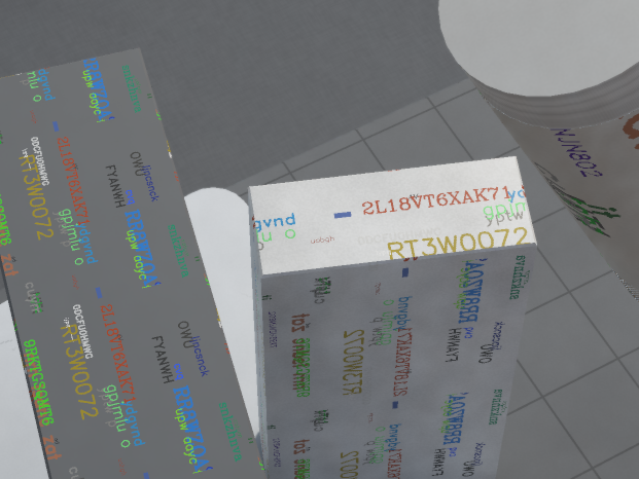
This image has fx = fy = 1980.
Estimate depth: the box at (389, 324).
70.2cm
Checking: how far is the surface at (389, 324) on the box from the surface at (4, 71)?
128.2cm
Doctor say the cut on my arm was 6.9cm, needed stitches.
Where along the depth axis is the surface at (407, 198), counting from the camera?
68cm
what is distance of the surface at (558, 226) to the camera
89.5cm
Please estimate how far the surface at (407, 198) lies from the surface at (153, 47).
128.9cm
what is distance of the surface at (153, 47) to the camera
194.2cm
